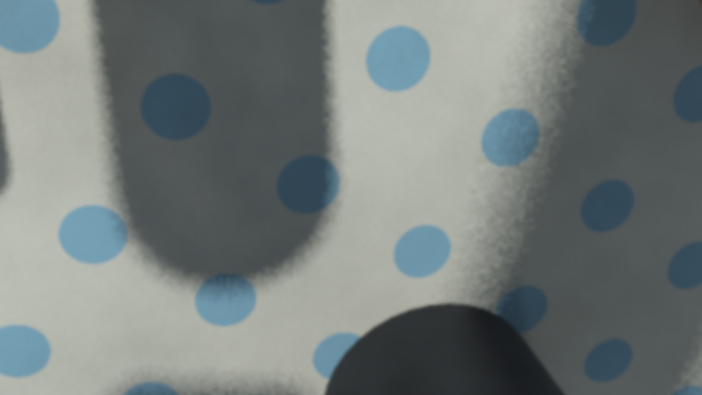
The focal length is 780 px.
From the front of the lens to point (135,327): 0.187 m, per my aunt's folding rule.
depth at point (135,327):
0.187 m.
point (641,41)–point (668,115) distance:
0.022 m.
